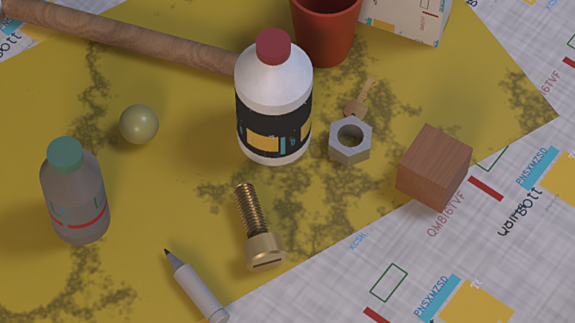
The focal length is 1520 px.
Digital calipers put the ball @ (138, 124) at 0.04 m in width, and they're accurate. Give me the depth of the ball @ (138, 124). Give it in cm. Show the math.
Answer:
True size ≈ 4.0 cm (your figure)
Endpoints: (118, 123), (158, 123)
Apparent size = 158 − 118 = 40 px
Depth = focal length × true size / apparent size = 1520 × 4.0 / 40 = 152.0 cm
